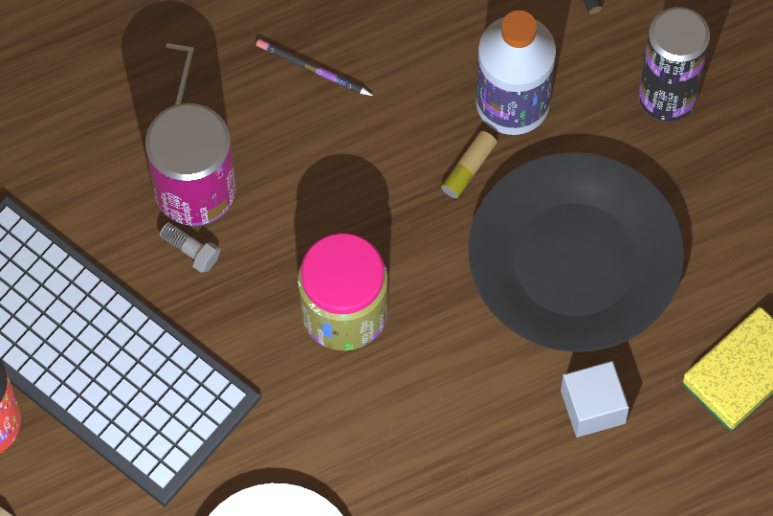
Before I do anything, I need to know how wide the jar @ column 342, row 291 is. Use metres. Roughly 0.08 metres
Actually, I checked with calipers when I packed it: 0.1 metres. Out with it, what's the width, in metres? 0.1 metres
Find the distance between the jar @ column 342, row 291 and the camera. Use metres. Roughly 3.47 metres
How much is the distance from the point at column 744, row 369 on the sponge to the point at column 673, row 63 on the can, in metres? Roughly 0.36 metres
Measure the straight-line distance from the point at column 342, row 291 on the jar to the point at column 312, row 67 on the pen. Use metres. Roughly 0.36 metres
